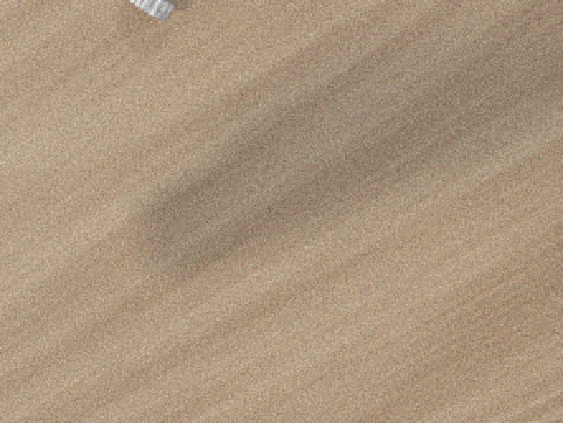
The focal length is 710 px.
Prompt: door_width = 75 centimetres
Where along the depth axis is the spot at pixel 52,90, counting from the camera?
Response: ~15.9 centimetres

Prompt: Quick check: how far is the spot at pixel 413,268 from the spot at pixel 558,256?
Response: ~3.6 centimetres

